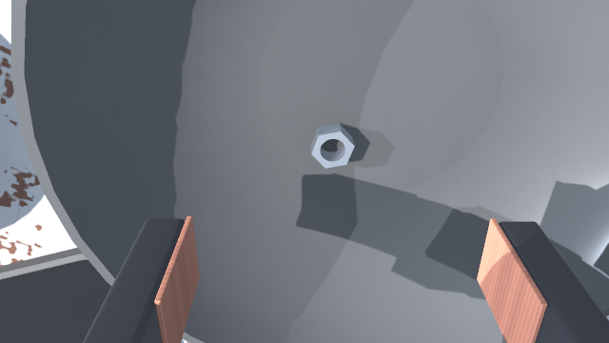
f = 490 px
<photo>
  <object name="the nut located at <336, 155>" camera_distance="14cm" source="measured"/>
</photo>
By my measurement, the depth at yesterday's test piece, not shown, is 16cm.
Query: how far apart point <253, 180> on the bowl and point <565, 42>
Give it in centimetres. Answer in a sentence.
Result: Taking depth into account, point <253, 180> on the bowl and point <565, 42> are 9.2 cm apart.
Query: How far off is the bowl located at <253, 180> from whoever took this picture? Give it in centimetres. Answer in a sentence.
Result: The bowl located at <253, 180> sits 14.6 cm from the camera.
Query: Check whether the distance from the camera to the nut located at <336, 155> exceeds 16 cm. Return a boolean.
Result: false
